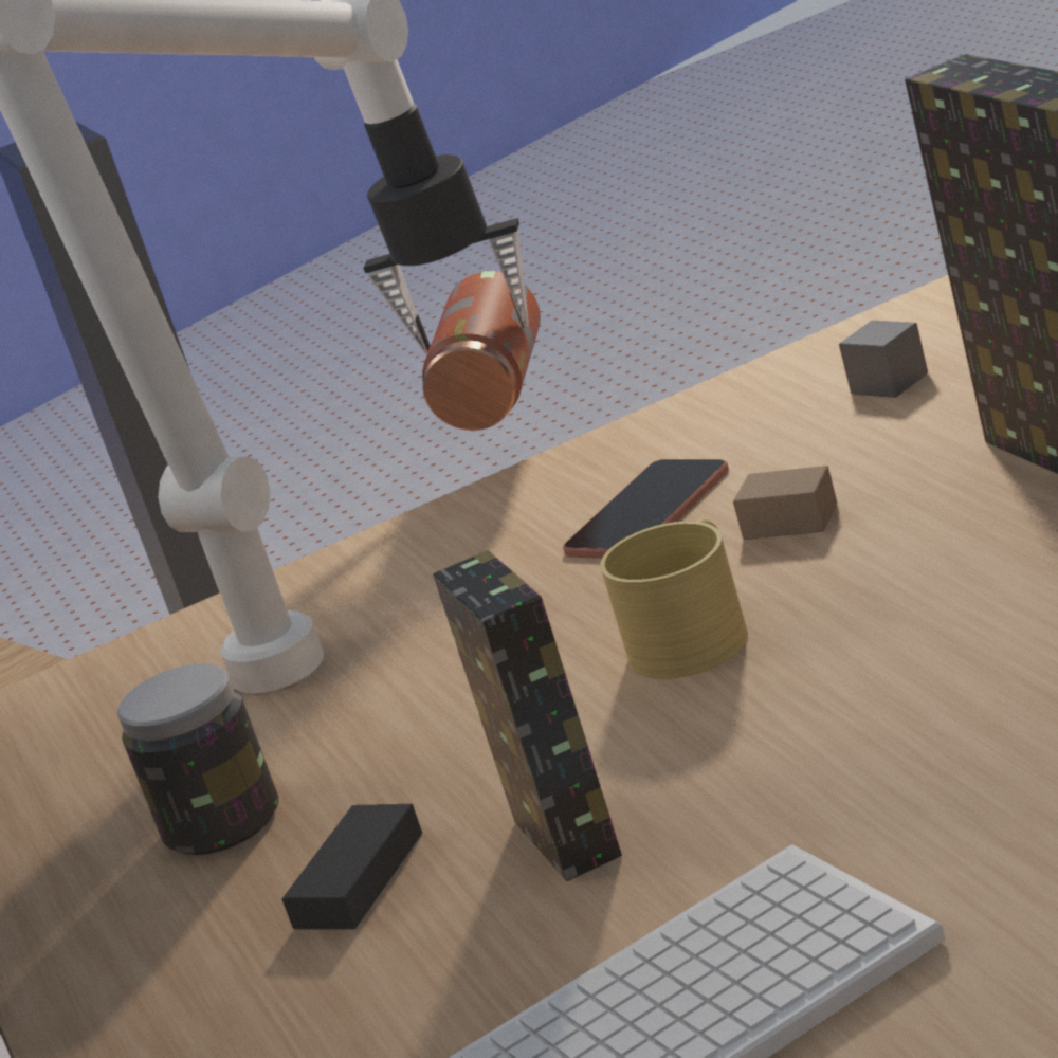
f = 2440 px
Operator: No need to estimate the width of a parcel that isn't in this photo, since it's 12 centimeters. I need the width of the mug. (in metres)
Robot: 0.08
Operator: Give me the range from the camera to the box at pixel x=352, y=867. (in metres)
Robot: 1.48
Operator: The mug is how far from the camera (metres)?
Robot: 1.61
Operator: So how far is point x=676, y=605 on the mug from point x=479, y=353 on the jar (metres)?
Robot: 0.42
